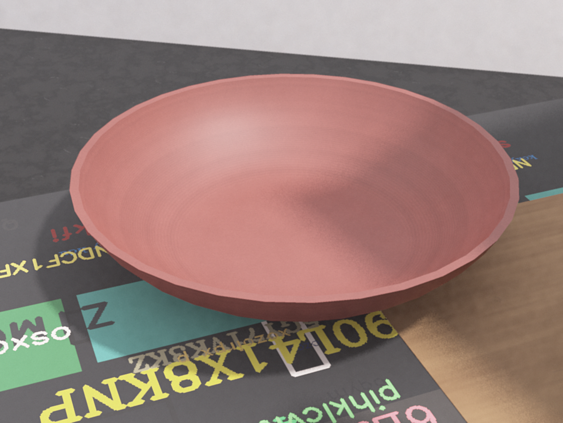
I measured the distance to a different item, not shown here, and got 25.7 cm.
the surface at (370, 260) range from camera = 32.5 cm
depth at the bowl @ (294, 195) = 36.2 cm
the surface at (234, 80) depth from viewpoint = 38.4 cm
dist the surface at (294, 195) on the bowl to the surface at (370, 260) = 5.2 cm
